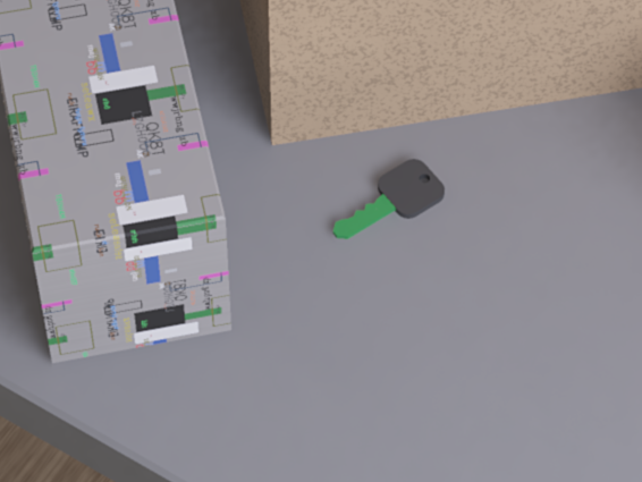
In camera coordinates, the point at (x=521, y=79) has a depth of 88 cm.
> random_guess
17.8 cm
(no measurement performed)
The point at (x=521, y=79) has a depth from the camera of 88 cm.
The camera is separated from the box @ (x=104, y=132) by 80 cm.
